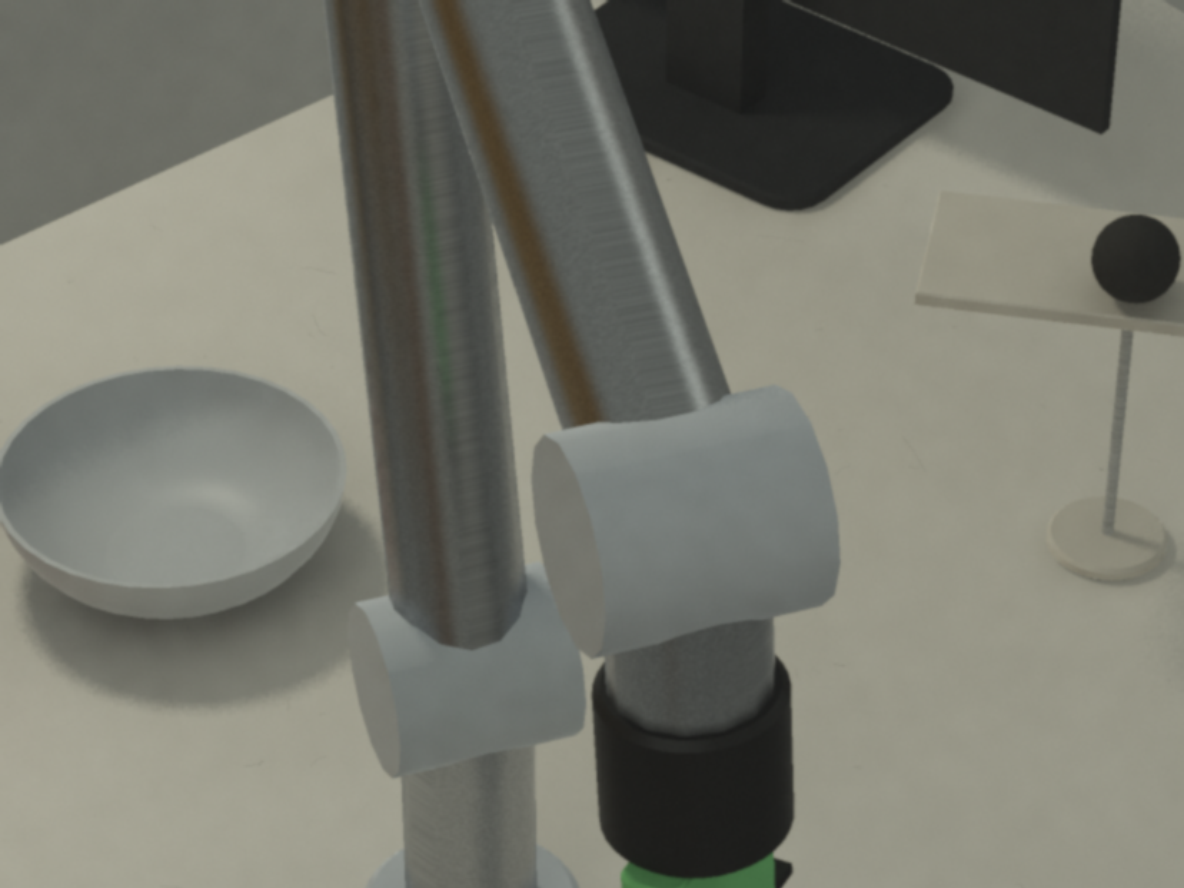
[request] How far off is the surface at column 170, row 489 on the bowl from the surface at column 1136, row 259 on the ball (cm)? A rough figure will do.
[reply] 52
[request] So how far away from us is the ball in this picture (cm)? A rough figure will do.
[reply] 202
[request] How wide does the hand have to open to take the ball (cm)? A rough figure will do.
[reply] 4
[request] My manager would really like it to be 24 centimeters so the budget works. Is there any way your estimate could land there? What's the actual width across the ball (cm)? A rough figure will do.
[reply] 4
